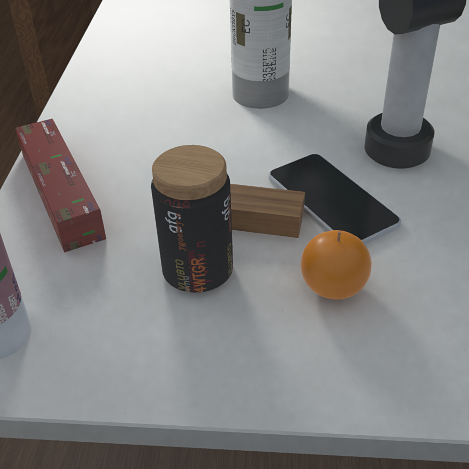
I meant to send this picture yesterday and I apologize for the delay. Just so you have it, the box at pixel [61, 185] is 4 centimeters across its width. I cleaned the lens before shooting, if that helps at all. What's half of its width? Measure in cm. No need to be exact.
2 centimeters.
